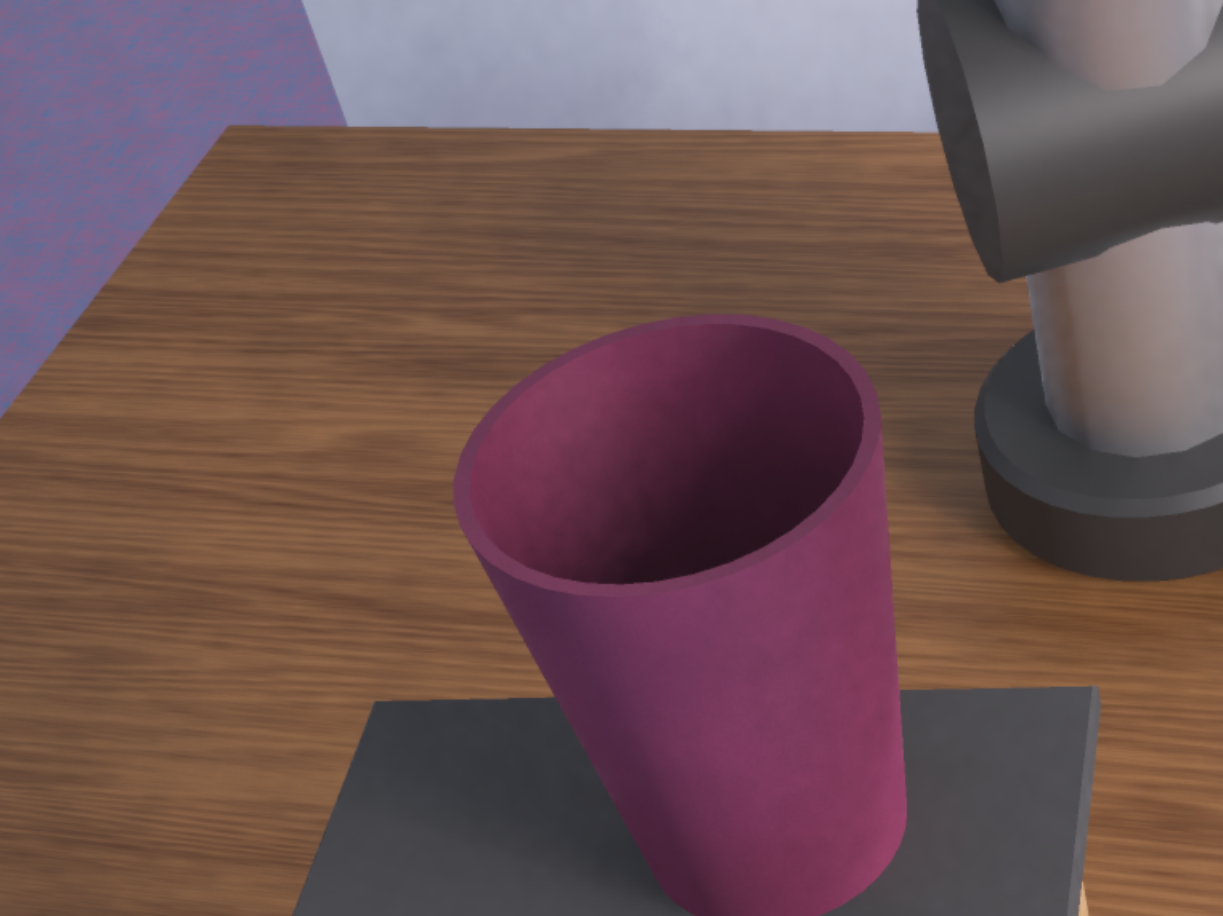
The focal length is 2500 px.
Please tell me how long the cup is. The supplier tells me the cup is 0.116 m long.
0.116 m
